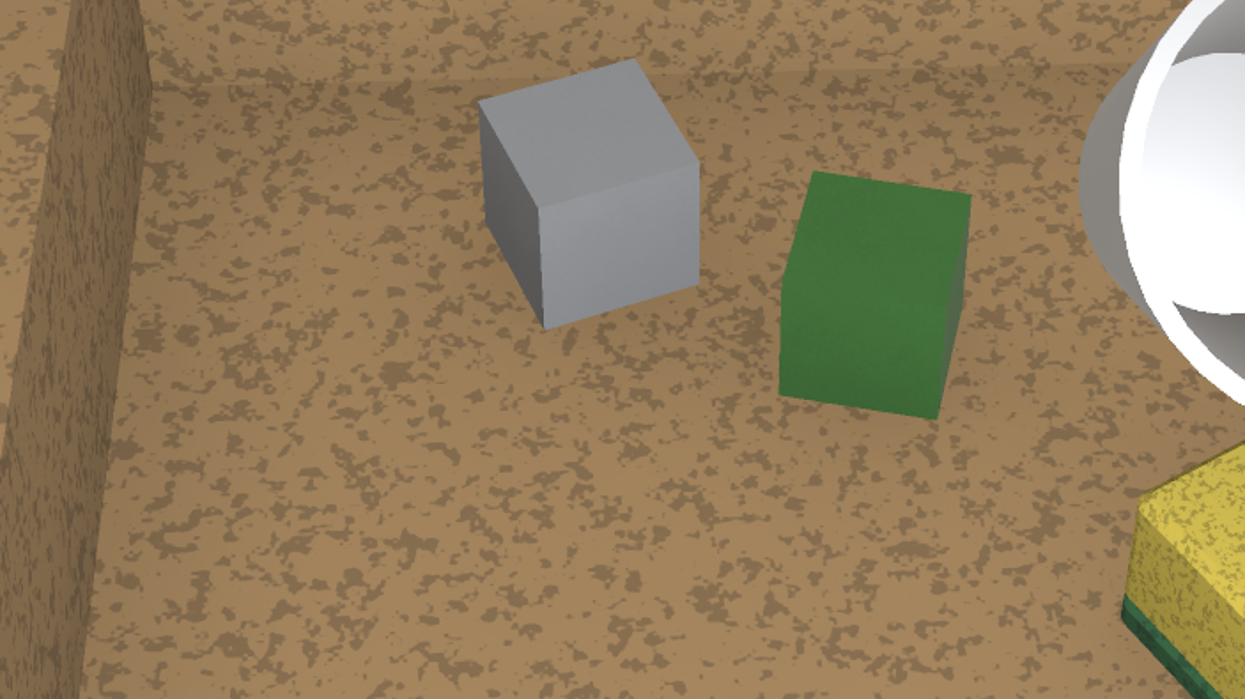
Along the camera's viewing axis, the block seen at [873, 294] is 0.533 m out.
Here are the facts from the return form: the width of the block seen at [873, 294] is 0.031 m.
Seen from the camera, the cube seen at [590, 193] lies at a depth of 0.539 m.
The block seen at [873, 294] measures 0.031 m across.
